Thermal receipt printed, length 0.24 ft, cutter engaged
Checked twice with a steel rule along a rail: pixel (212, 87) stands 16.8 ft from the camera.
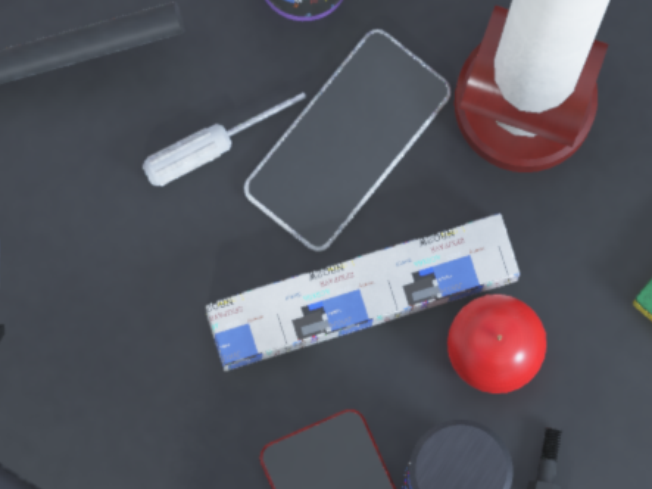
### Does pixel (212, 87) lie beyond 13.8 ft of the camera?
yes

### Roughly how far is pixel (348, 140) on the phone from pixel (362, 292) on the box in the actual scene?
0.5 ft

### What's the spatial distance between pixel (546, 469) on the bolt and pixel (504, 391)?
0.3 ft

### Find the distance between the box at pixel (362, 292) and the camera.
16.6 ft

